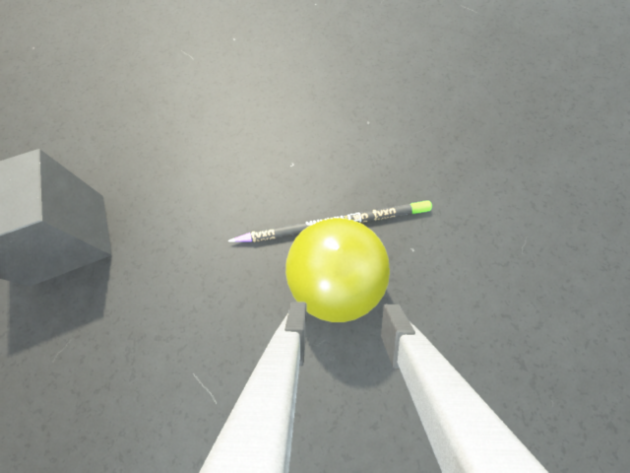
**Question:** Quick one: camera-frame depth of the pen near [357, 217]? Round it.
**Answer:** 7 inches

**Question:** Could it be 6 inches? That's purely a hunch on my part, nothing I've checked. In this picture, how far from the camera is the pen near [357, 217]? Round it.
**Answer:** 7 inches

